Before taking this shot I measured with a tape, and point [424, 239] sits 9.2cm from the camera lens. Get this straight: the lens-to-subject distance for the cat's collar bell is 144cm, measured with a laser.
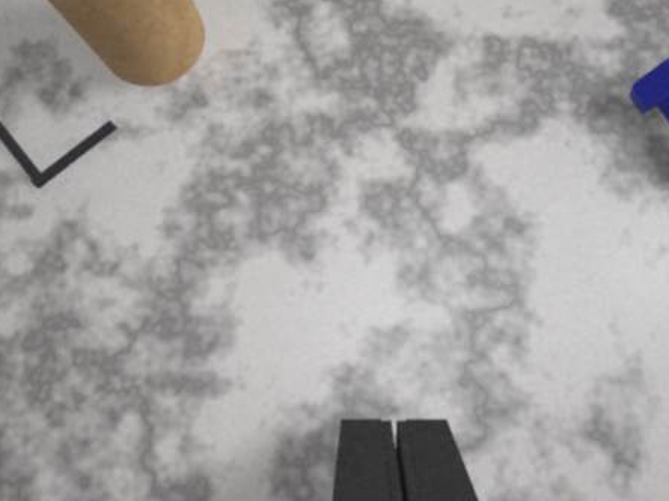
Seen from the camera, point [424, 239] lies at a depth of 9.2cm.
